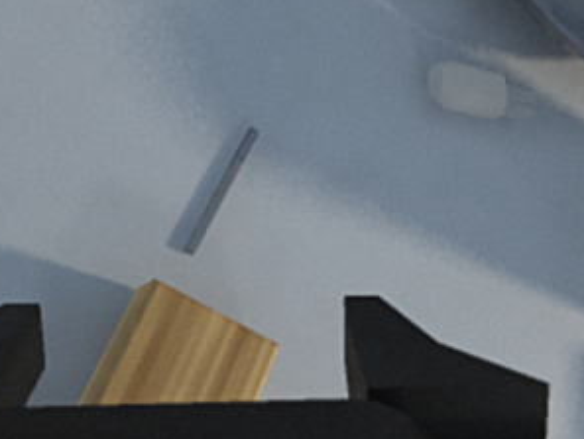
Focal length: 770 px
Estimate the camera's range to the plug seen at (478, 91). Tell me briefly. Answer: 274 millimetres from the camera.
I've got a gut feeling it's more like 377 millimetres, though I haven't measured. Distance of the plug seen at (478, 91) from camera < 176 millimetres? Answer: No.
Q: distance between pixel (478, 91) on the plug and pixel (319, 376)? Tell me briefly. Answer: Roughly 116 millimetres.
